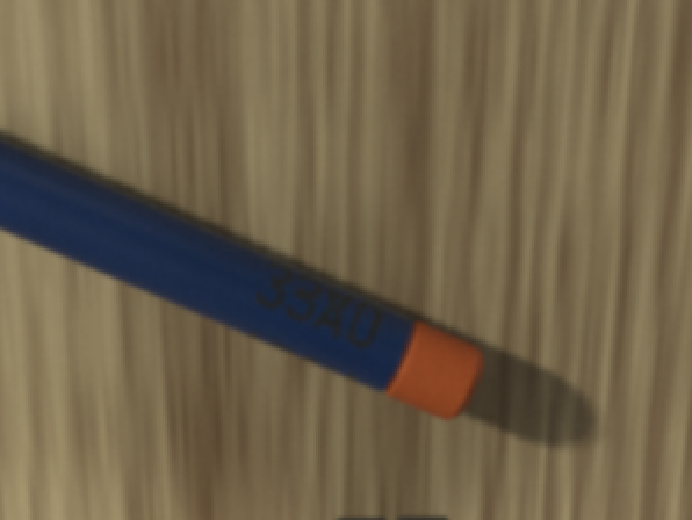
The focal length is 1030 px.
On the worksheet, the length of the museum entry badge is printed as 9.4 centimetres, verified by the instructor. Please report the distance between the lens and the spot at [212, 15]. 12.6 centimetres.
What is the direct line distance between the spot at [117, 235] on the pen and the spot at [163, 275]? 0.7 centimetres.
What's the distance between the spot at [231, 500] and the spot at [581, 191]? 6.4 centimetres.
